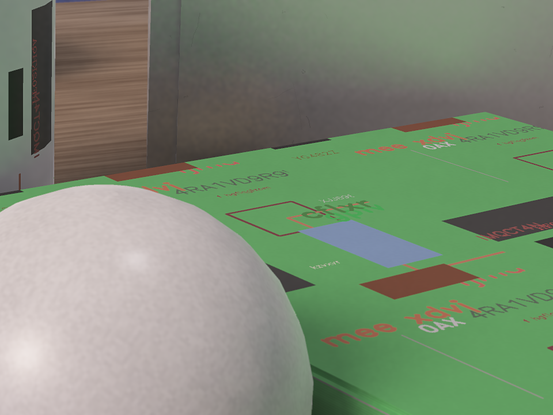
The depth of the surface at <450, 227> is 30 centimetres.
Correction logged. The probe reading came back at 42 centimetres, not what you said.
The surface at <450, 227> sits 42 centimetres from the camera.
